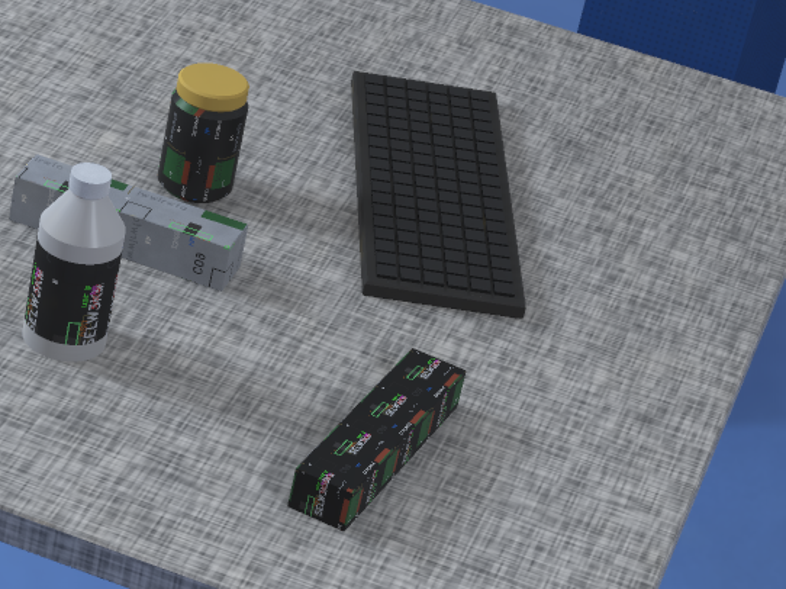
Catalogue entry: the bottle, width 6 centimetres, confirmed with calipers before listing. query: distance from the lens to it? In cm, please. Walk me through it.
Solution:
True span = 6.0 cm (from the question)
Opposite edges: (35, 255), (118, 269)
Apparent span = √((118 - 35)² + (269 - 255)²) = 84 px
Focal length ≈ 3020 px
Distance = focal length × true span / apparent span = 3020 × 6.0 / 84 = 215.7 cm
